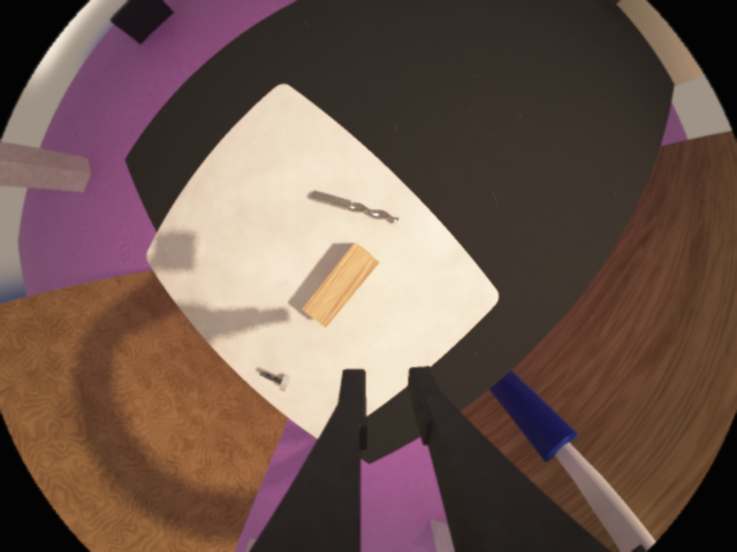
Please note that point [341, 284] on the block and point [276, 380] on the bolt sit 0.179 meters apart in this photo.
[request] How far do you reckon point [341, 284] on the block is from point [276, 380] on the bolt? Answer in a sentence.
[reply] The vector from point [341, 284] on the block to point [276, 380] on the bolt has a length of 0.179 meters.
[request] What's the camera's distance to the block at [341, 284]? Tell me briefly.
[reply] The scene depth at the block at [341, 284] is 0.266 meters.
